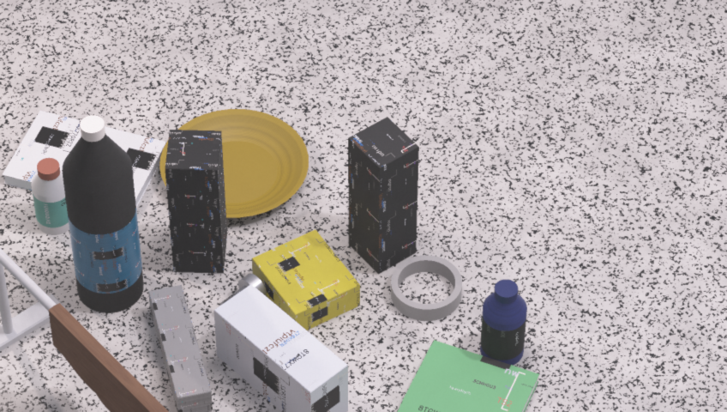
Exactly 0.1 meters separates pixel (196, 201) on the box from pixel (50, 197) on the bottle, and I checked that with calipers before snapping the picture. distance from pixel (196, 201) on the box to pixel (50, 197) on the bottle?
0.1 meters
